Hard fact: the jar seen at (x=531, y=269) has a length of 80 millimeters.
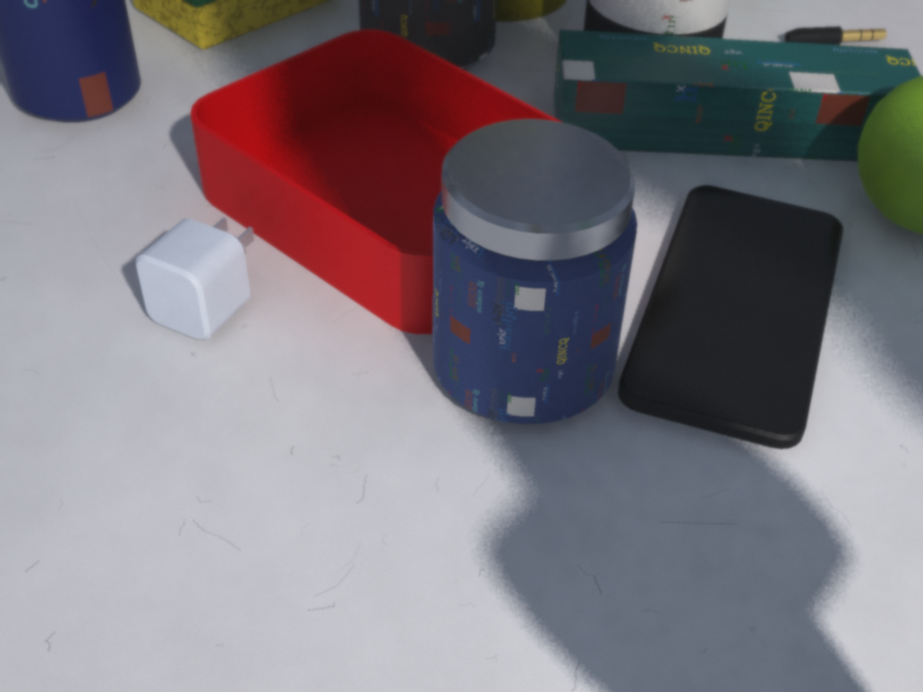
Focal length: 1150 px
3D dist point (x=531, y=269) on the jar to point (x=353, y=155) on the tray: 146 millimeters
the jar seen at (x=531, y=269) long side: 80 millimeters
